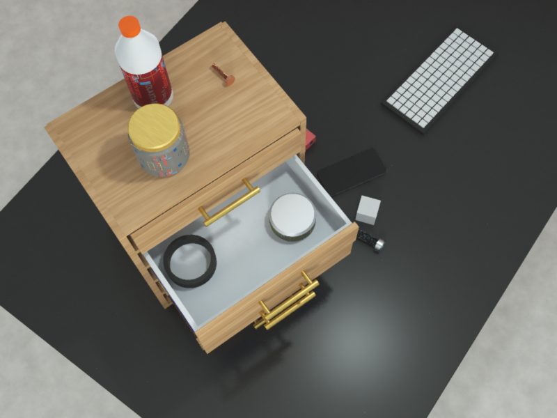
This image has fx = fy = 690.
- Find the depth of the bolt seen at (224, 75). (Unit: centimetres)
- Close to 118.8 centimetres.
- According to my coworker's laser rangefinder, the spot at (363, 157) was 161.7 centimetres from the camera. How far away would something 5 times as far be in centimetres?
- Going by the figure you gave, it's 808.5 centimetres.
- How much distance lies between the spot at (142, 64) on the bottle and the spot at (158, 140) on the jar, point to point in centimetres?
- I get 11.9 centimetres.
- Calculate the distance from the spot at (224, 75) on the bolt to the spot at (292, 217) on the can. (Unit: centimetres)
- It comes to 27.5 centimetres.
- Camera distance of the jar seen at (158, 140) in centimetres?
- Depth: 104.3 centimetres.
